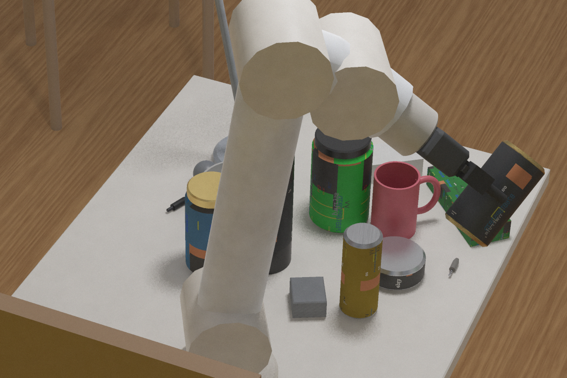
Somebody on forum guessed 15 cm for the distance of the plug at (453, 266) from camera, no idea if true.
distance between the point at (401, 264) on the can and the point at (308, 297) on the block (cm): 15
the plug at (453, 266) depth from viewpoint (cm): 257
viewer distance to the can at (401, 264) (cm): 253
